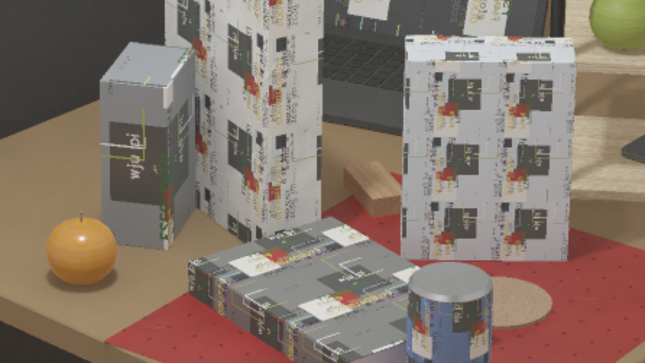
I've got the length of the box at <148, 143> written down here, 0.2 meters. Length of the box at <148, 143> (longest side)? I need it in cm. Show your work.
Actual span = 20.0 cm (as stated)
There's nothing to calculate: the length is 20.0 cm.
